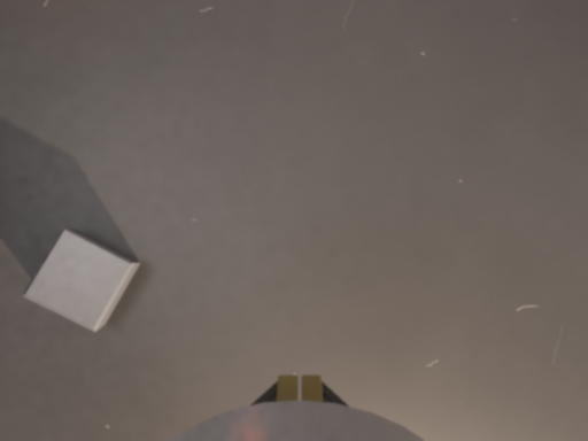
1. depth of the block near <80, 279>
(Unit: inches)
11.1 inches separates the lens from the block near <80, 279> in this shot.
11.1 inches
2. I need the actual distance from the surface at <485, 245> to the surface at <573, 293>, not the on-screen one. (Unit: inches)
roughly 3.2 inches
